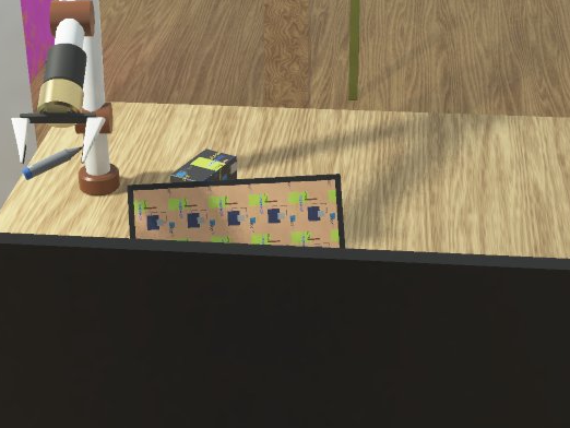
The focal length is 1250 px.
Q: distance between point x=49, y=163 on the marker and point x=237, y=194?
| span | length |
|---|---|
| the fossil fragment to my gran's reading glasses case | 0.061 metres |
0.3 metres
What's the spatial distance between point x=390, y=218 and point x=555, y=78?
2.83 metres
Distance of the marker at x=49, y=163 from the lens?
1.76 metres
